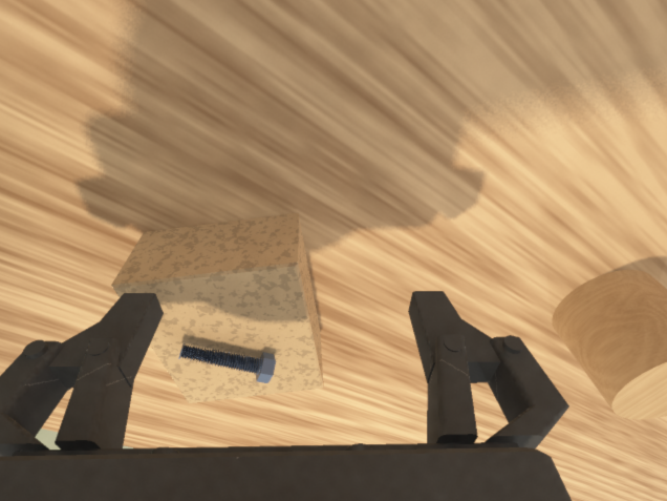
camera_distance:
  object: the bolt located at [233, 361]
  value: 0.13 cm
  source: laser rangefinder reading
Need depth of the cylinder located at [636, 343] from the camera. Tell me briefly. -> 0.143 meters from the camera.
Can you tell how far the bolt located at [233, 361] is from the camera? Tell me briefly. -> 0.13 cm can't be right. It looks like about 0.127 meters.
